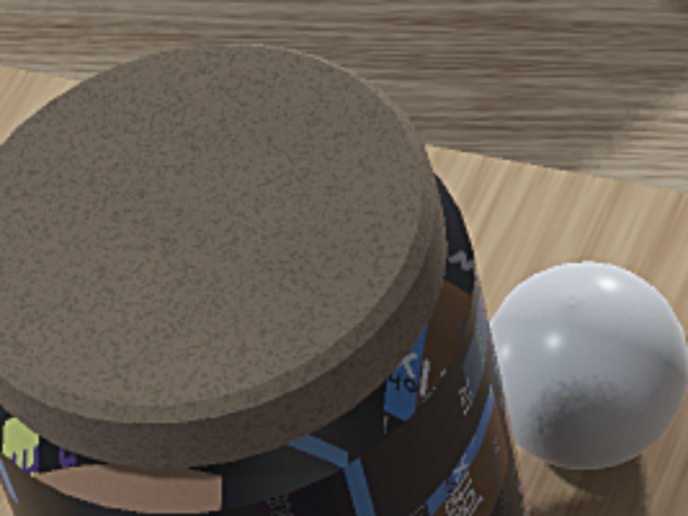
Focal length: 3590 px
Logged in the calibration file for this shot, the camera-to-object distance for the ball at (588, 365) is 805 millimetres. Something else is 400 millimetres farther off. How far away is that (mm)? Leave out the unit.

1205

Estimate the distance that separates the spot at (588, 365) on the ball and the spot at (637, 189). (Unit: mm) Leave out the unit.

99

